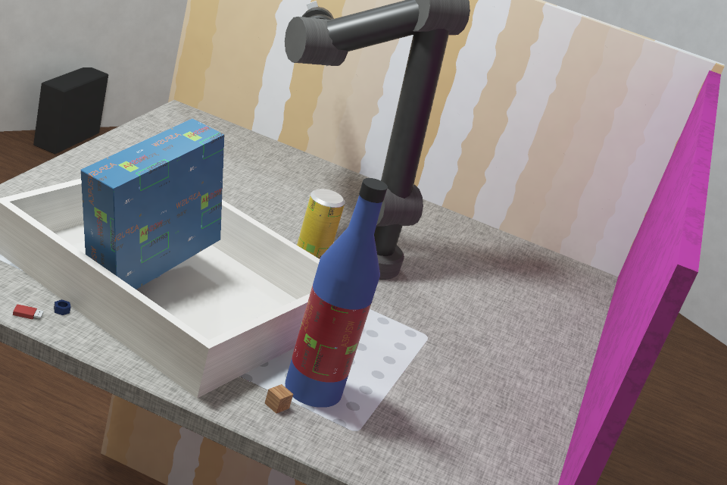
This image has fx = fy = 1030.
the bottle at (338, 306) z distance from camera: 1.2 metres.
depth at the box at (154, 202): 1.3 metres.
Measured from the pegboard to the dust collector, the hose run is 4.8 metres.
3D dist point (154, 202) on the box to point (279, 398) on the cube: 0.3 metres.
